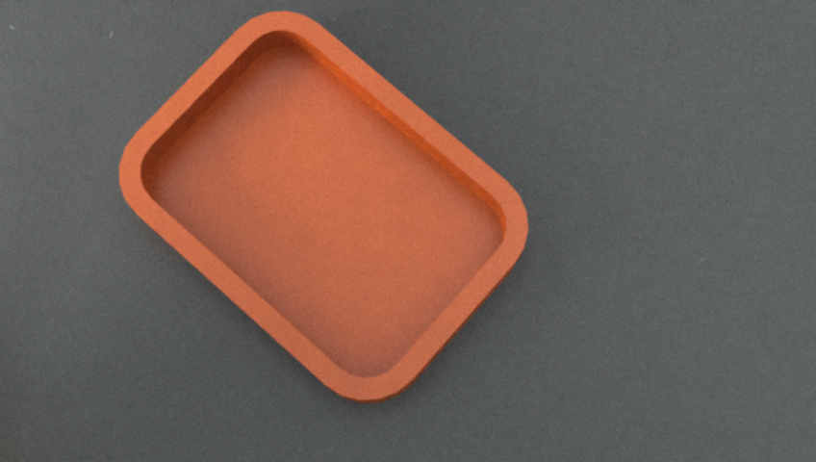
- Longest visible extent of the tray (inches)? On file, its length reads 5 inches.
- 5 inches
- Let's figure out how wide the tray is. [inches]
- 4 inches
